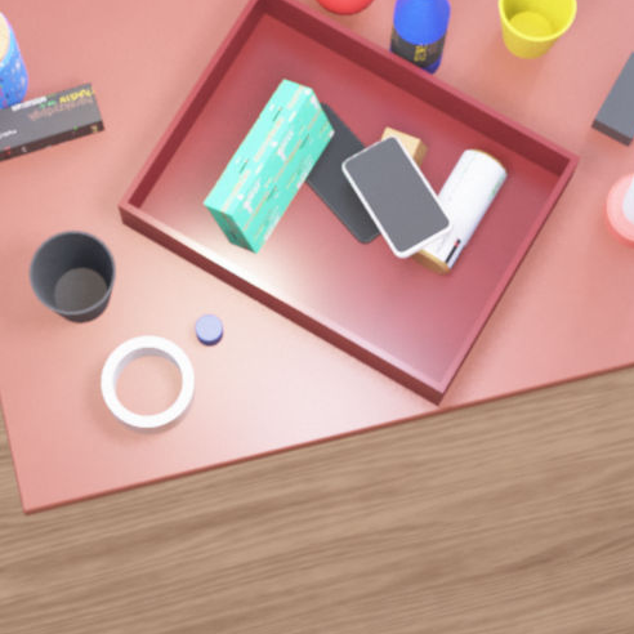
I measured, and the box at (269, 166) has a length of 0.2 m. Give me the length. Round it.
0.2 m.
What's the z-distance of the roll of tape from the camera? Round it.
About 2.6 m.
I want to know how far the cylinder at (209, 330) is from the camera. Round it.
About 2.6 m.
